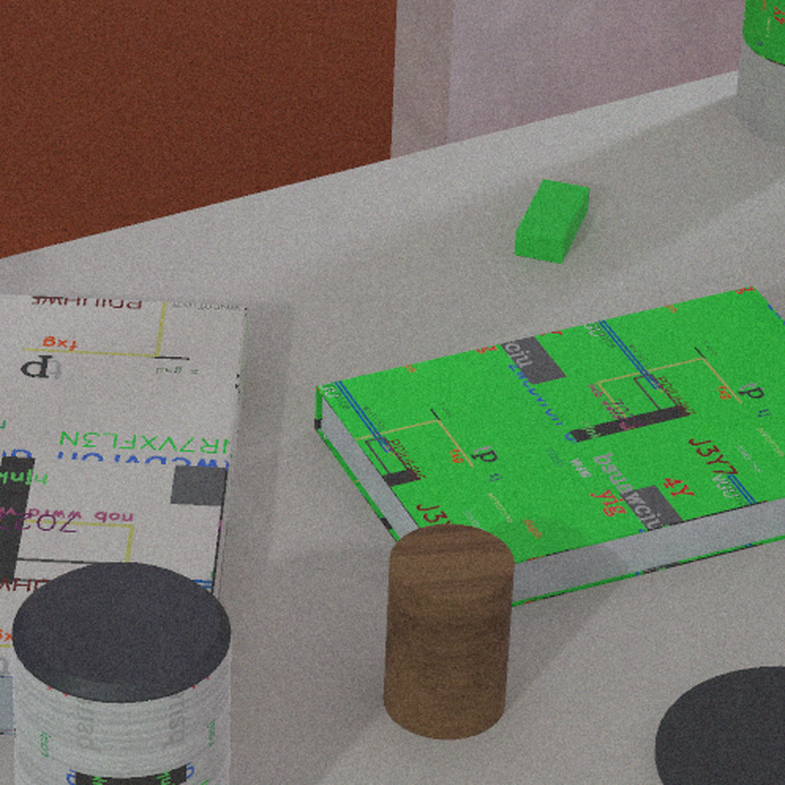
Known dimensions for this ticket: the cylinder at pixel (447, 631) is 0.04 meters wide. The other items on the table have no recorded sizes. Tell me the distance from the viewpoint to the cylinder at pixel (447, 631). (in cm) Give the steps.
True span ≈ 4.0 cm (your figure)
Endpoints: (387, 629), (509, 634)
Span in pixels = sqrt((509 - 387)^2 + (634 - 629)^2) = 122 px
Focal length ≈ 4290 px
Depth = focal length * true span / span in pixels = 4290 * 4.0 / 122 = 140.7 cm
